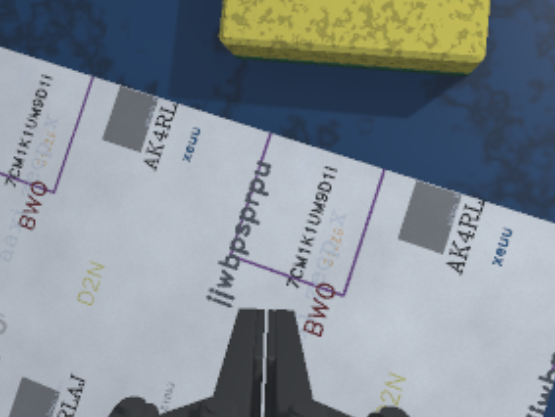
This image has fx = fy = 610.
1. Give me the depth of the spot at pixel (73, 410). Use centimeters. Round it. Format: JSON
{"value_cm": 26}
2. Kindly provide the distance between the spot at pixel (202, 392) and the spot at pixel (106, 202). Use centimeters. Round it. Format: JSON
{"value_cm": 9}
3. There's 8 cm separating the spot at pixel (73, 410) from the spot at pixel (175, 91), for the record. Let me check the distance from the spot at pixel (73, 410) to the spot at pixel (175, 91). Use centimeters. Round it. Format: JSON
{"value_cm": 8}
